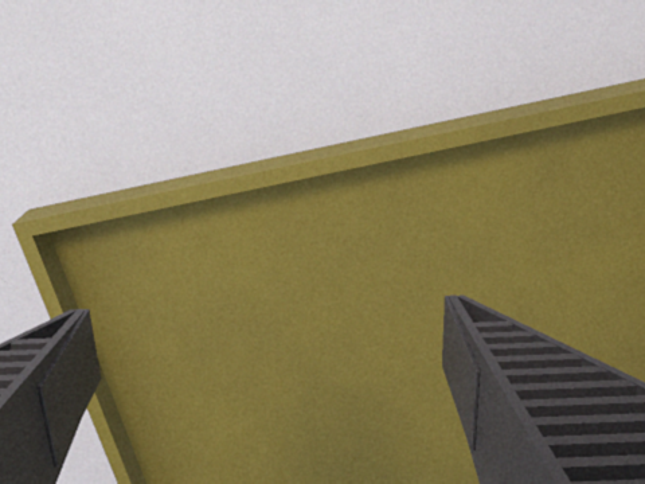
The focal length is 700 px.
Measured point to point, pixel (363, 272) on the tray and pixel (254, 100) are 80 millimeters apart.
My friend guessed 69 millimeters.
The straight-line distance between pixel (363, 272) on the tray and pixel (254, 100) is 80 millimeters.
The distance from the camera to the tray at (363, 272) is 278 millimeters.
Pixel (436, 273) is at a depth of 279 millimeters.
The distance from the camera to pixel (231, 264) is 276 millimeters.
